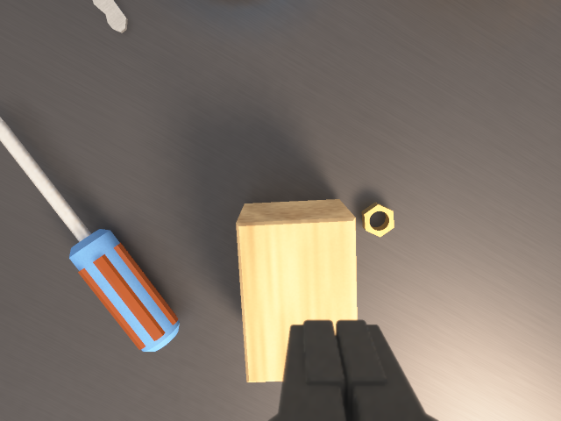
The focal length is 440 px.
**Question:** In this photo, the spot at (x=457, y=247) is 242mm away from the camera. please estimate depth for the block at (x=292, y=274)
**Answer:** about 190mm

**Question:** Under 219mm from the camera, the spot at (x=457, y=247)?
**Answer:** no

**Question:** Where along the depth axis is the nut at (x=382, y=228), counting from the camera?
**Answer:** about 234mm

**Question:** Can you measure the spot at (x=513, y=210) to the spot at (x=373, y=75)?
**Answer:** about 105mm

